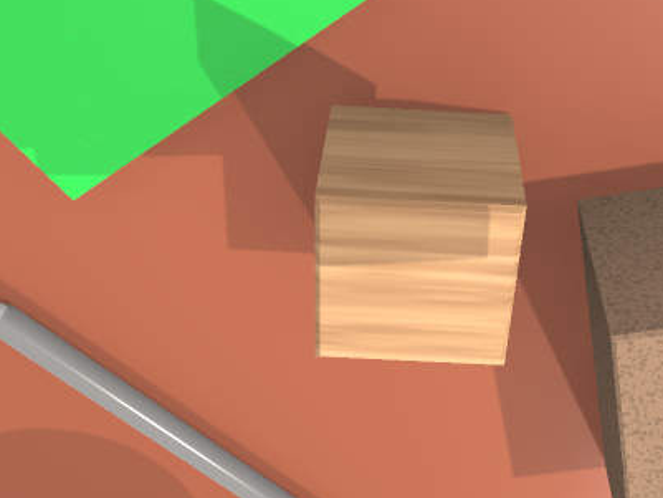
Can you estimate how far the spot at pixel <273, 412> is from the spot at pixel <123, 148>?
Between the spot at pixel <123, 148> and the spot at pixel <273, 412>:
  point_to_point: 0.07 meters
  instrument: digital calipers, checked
0.07 meters
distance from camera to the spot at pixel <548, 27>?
0.151 meters
